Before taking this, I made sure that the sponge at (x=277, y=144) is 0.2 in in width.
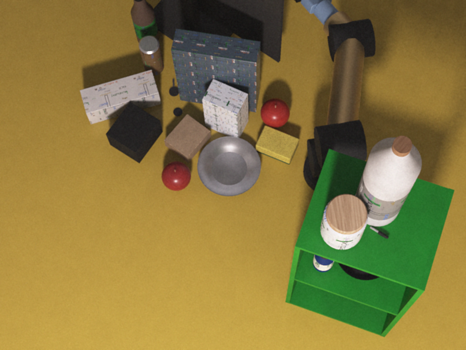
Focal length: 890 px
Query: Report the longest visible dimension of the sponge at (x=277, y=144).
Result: about 0.3 ft
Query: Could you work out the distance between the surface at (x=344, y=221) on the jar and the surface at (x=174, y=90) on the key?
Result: about 3 ft
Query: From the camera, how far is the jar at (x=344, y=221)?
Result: about 5.1 ft
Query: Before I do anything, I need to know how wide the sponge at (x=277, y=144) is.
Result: Roughly 0.2 ft. The 0.2 in figure must have the wrong number or unit.
